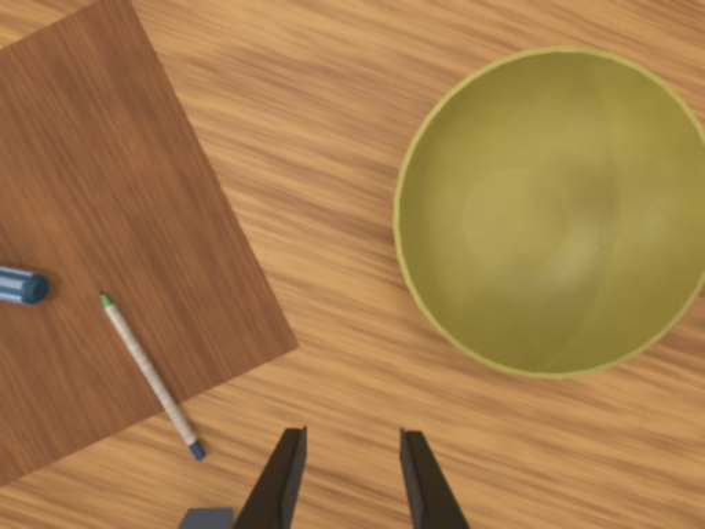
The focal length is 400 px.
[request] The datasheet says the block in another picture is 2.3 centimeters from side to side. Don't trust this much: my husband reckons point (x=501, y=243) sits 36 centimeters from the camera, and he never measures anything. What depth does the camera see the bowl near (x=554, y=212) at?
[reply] 27.2 centimeters
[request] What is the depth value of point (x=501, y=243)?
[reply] 27.3 centimeters
